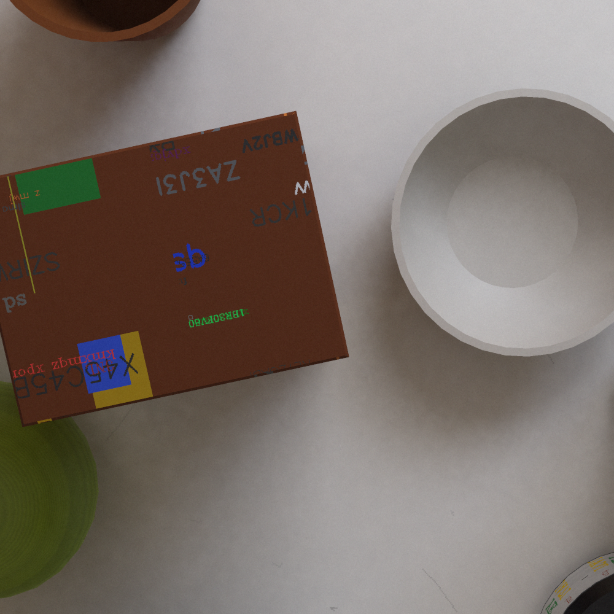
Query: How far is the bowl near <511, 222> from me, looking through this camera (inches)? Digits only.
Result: 21.2
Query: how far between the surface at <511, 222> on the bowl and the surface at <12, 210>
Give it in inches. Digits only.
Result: 9.1
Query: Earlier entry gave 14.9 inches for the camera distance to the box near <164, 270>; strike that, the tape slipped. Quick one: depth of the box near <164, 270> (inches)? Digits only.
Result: 14.6
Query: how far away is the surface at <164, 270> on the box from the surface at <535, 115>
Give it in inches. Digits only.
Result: 8
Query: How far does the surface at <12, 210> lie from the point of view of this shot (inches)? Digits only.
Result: 14.6
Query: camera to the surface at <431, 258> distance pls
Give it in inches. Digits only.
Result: 20.9
